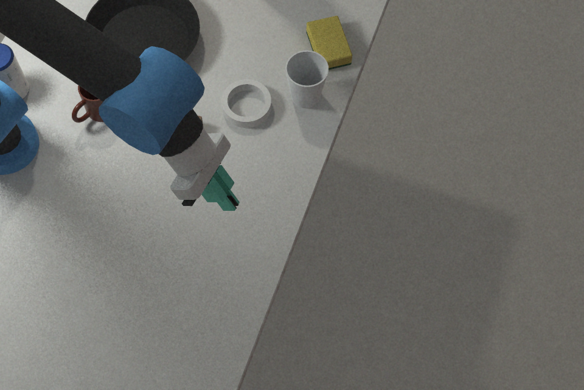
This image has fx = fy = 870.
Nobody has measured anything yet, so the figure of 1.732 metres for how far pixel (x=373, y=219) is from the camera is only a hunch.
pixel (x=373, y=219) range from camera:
2.571 metres
